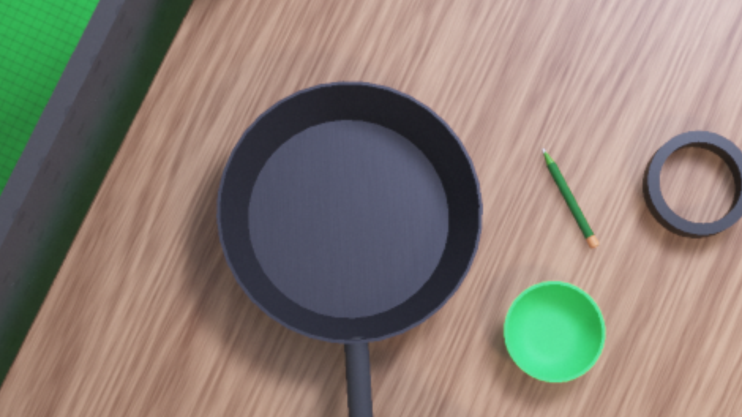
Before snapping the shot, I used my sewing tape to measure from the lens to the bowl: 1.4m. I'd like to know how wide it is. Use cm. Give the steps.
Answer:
Distance from the camera = 140.0 cm (given)
Endpoints: (504, 331), (605, 331)
Size in pixels = 605 - 504 = 101 px
Focal length: about 1500 px
Actual size = distance from the camera * size in pixels / focal length = 140.0 * 101 / 1500 = 9.4 cm
